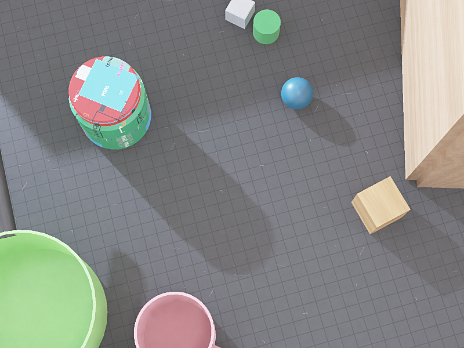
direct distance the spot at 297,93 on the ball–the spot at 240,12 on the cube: 5.3 inches
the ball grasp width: 1.5 inches
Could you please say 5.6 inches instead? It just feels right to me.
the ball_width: 1.5 inches
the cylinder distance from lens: 38 inches
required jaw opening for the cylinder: 1.3 inches
